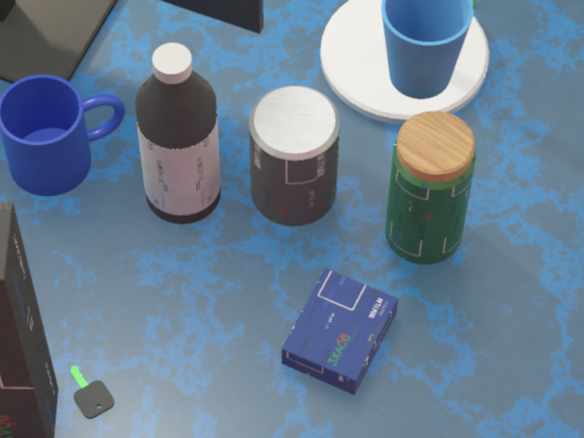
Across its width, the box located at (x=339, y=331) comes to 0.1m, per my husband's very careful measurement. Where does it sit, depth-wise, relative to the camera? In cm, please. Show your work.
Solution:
Physical size = 10.0 cm, as given
Edge pixels: (302, 312), (377, 350)
Size in pixels = √((377 - 302)² + (350 - 312)²) = 84 px
Focal length ≈ 1720 px
Distance from the camera = focal length × physical size / size in pixels = 1720 × 10.0 / 84 = 204.8 cm
